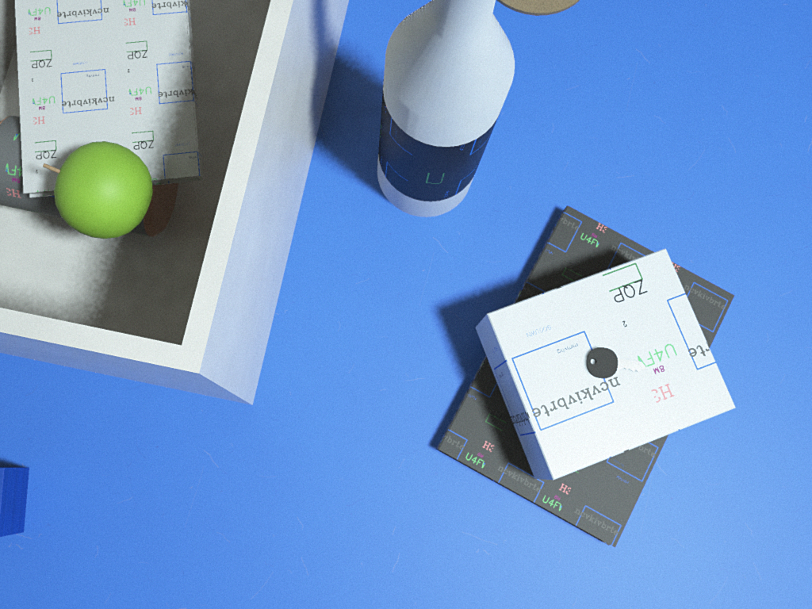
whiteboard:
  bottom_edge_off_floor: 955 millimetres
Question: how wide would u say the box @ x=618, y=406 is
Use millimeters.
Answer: Approx. 144 millimetres

